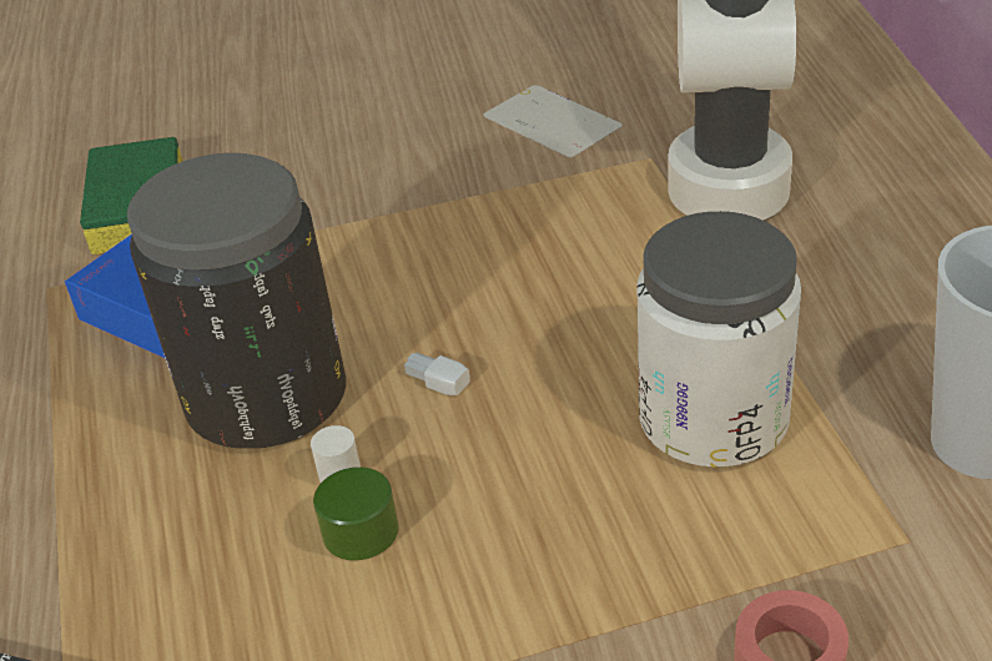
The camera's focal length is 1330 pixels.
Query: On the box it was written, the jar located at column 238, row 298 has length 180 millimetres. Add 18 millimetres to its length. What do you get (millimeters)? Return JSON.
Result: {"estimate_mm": 198}
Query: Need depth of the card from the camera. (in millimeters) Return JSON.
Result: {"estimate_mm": 1113}
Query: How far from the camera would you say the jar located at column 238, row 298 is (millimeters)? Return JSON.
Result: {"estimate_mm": 750}
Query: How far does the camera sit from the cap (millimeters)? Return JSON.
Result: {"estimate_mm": 791}
